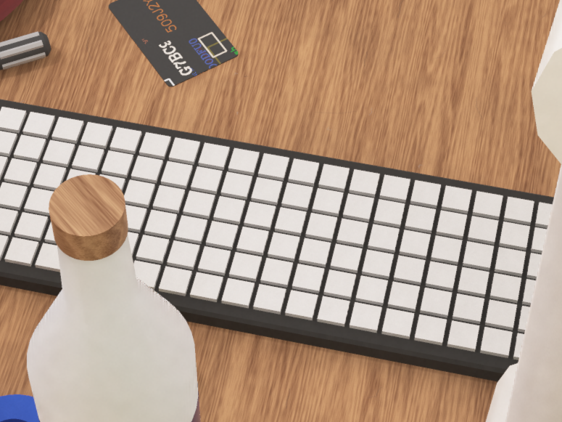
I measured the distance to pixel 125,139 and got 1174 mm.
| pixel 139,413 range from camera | 816 mm |
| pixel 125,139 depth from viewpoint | 1174 mm |
